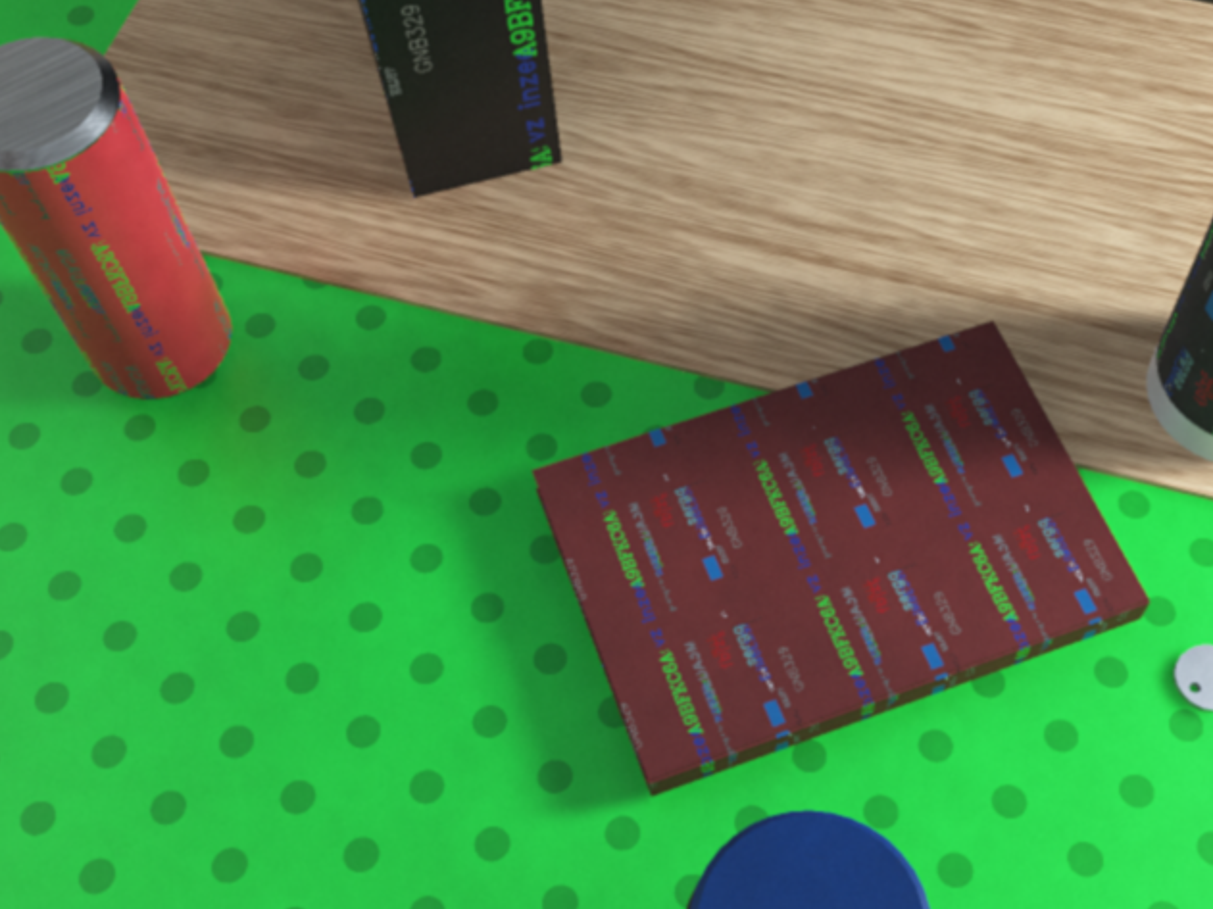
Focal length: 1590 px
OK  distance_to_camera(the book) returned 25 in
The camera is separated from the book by 25 in.
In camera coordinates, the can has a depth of 23 in.
